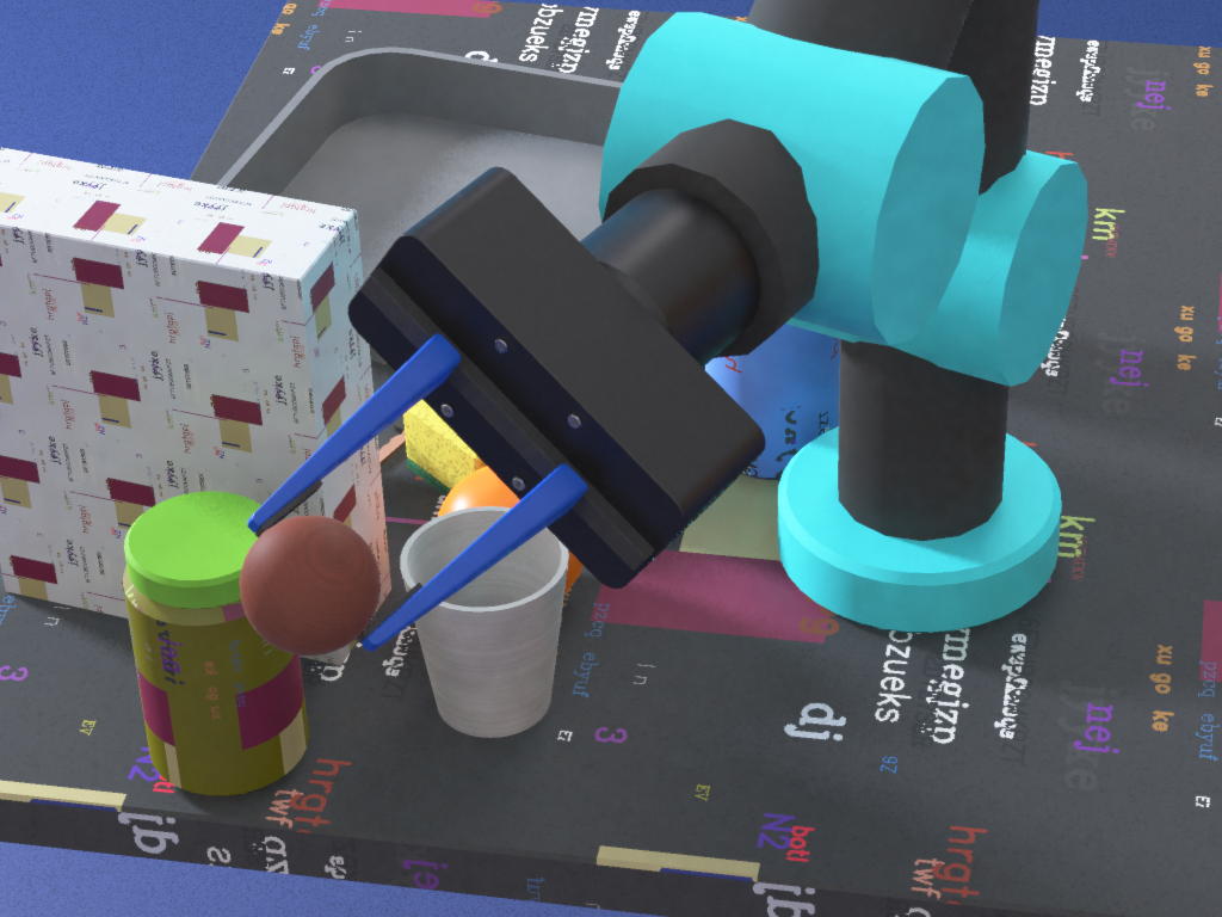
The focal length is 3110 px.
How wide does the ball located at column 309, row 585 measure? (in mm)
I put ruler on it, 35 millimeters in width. 35 millimeters.
